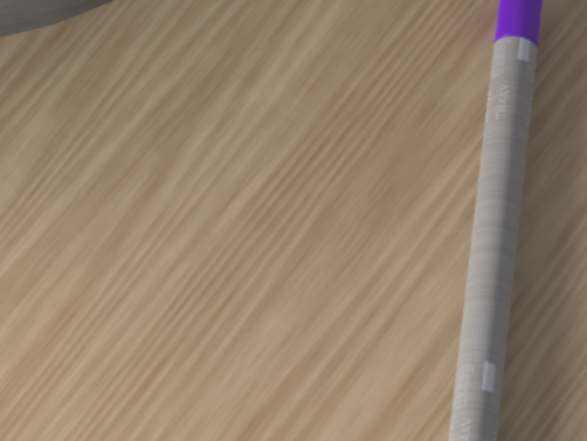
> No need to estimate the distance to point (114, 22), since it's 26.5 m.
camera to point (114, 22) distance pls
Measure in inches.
That 26.5 m doesn't fit this picture. I'd estimate 26.5 in.
